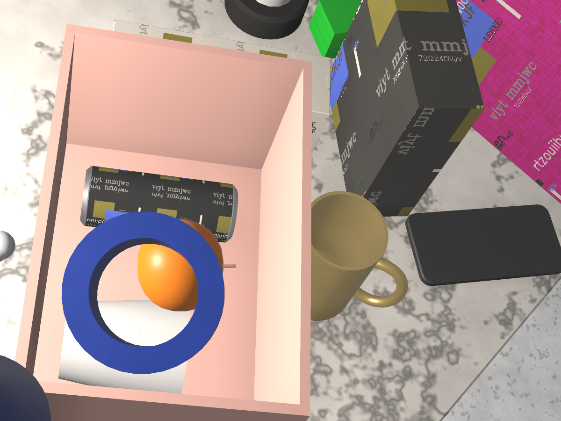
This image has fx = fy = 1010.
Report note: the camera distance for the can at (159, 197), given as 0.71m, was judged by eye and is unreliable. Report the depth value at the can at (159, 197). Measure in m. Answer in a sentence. I'd say 0.876m.
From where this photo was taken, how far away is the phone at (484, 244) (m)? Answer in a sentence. The camera is 0.985m from the phone at (484, 244).
